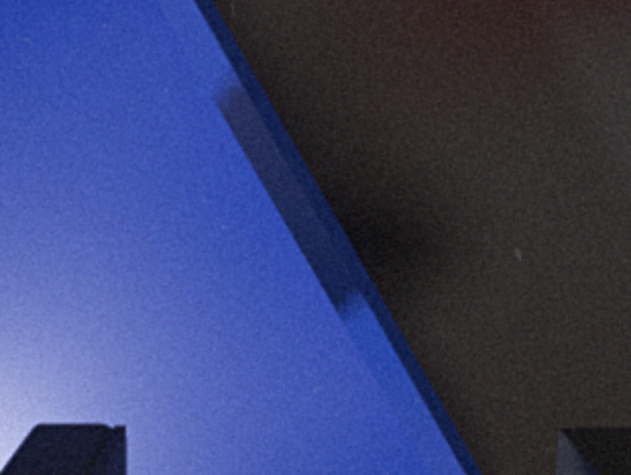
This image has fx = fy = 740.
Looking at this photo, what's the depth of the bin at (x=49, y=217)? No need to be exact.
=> ~0.19 m
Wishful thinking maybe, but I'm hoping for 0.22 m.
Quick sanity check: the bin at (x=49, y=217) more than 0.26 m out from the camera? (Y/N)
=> N
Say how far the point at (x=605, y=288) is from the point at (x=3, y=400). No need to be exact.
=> ~0.16 m
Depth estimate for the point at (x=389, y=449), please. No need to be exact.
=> ~0.2 m
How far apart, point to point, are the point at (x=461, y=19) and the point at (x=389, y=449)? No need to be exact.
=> ~0.11 m
